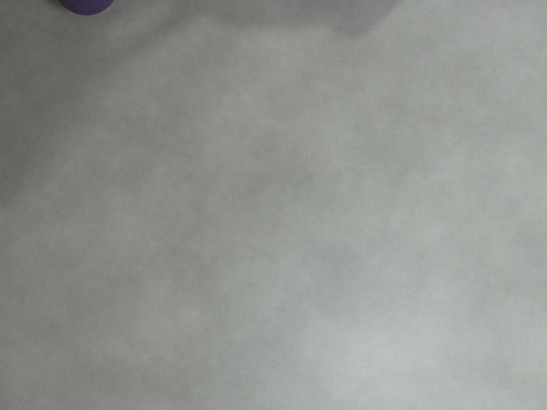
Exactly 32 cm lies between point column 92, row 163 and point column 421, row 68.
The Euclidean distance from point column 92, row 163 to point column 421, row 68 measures 32 cm.
